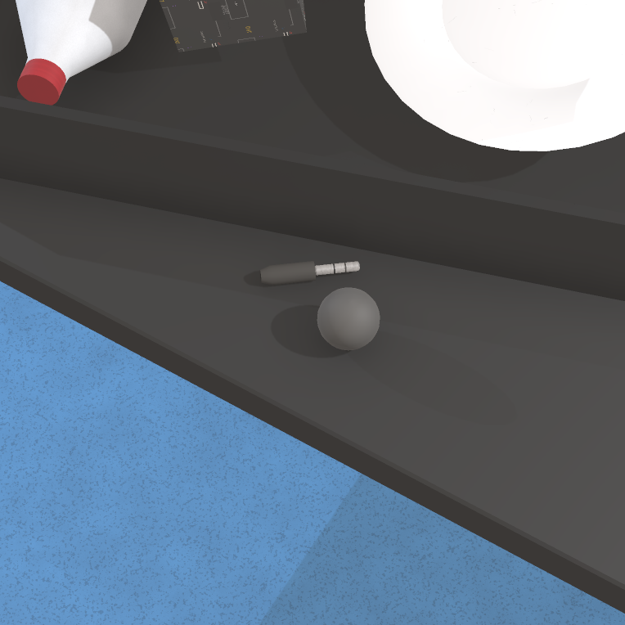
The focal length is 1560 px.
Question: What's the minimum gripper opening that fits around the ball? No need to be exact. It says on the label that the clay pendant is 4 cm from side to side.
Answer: 4 cm.

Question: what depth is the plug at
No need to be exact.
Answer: 102 cm.

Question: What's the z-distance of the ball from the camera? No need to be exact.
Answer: 97 cm.

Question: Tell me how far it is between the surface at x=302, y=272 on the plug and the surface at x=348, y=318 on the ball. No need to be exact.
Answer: 7 cm.

